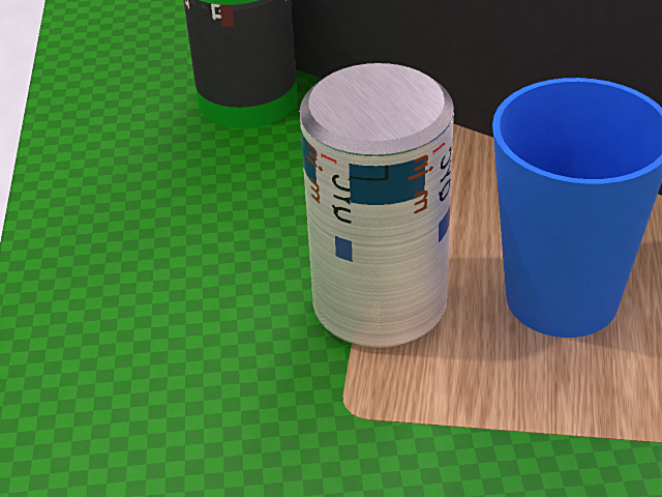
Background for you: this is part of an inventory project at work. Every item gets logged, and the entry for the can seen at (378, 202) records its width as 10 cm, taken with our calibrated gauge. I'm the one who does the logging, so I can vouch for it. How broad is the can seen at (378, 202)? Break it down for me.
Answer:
Real span = 10.0 cm (from the question)
There's nothing to calculate: the width is 10.0 cm.
